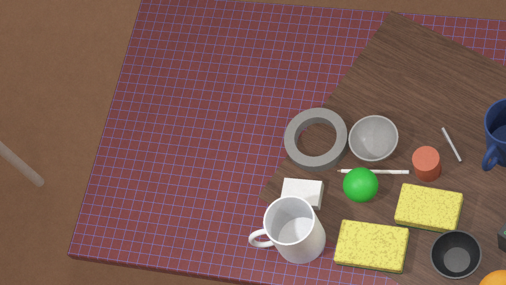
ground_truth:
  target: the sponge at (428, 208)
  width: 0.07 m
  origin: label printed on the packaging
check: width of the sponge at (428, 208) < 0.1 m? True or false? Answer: True
